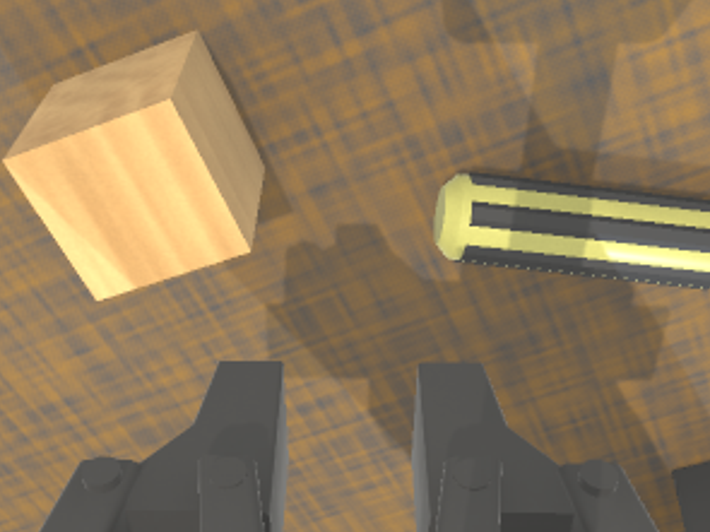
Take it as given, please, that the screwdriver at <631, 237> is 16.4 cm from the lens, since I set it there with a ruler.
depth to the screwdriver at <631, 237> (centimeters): 16.4
